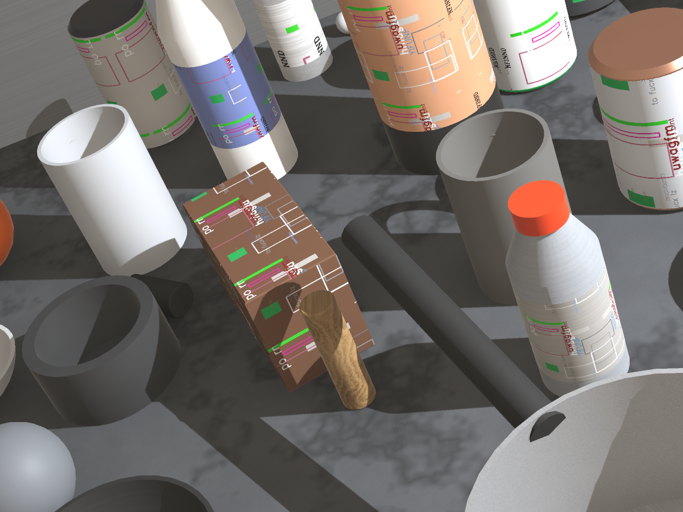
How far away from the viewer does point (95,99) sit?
1391 millimeters

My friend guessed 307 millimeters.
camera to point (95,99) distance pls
1391 millimeters

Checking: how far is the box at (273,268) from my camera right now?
789 millimeters

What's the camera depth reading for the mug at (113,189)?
921 millimeters

